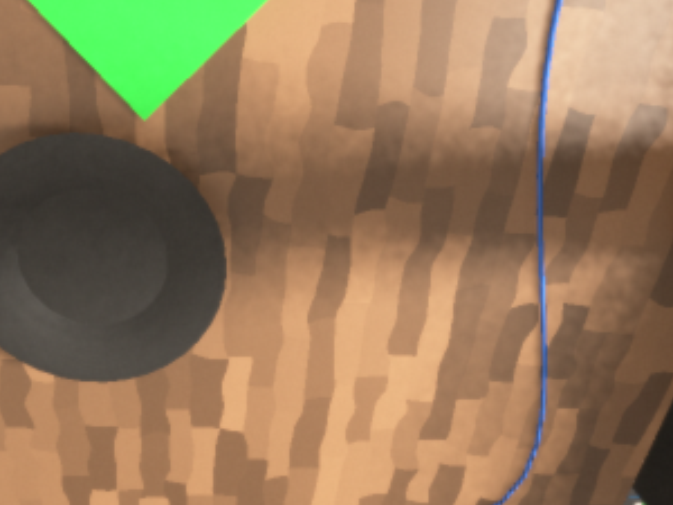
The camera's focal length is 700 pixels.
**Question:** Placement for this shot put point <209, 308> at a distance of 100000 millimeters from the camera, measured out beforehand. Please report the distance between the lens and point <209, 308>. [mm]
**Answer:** 100000 millimeters can't be right. It looks like about 370 millimeters.

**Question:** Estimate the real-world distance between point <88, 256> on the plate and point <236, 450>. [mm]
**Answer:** 160 millimeters

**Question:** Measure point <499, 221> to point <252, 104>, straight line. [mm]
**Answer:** 148 millimeters

